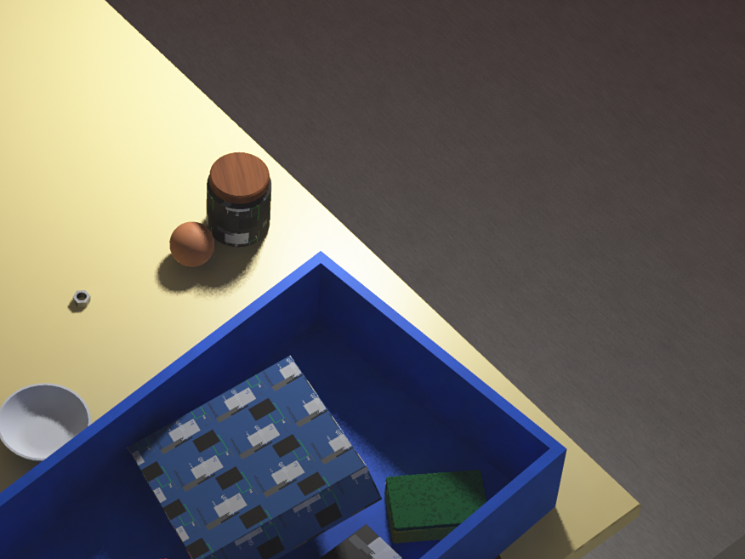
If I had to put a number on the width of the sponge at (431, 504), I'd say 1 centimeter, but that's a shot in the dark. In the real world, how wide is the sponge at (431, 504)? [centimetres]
It's about 8 centimeters across.
